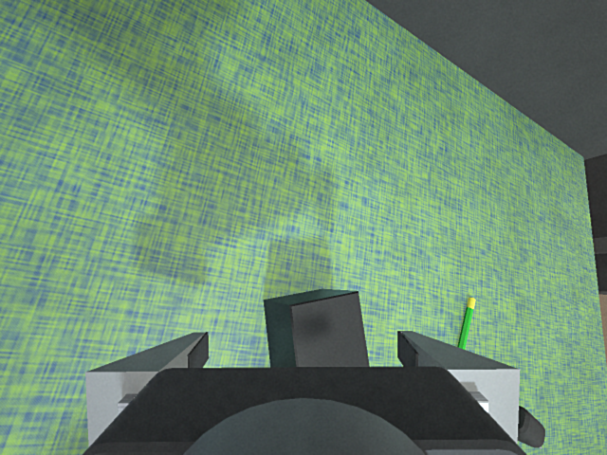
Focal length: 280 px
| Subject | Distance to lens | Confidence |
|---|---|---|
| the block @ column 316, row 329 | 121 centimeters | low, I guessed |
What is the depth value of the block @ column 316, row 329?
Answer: around 17.1 centimeters
